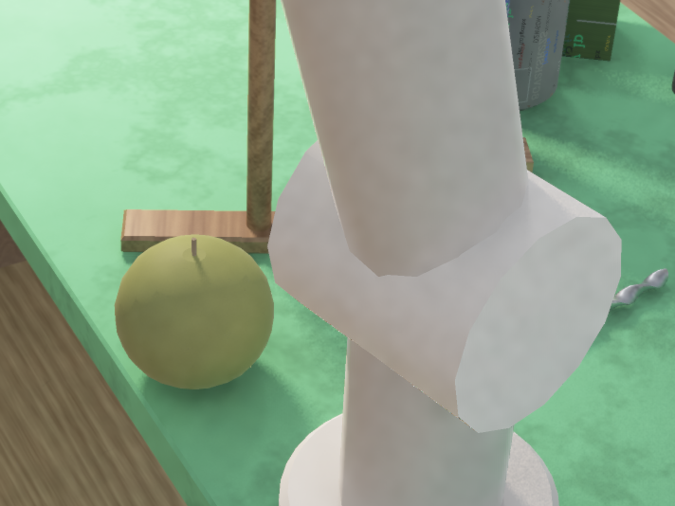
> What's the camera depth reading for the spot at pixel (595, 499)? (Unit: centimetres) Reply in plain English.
Its depth is about 82.2 cm.
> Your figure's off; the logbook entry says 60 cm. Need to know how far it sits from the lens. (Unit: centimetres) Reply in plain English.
Depth: 60 cm.
